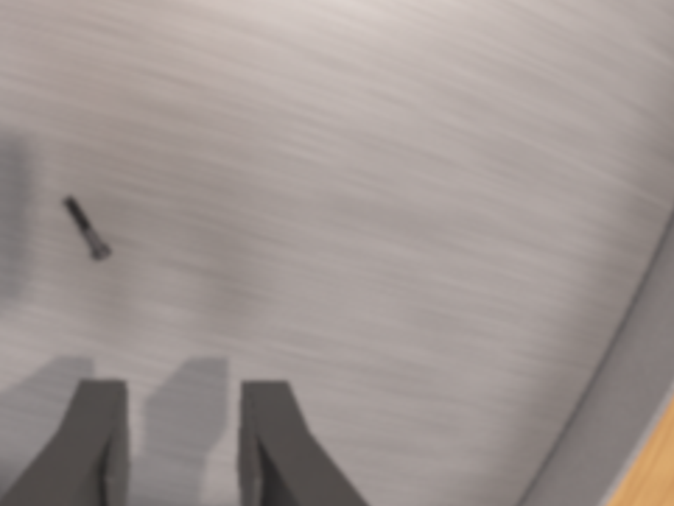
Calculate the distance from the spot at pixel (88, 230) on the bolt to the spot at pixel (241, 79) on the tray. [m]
0.048

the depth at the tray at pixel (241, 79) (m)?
0.159

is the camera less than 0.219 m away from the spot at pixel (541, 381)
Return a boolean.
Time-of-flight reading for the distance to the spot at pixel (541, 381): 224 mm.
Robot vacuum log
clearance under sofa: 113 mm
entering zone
false

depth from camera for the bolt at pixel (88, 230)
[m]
0.169

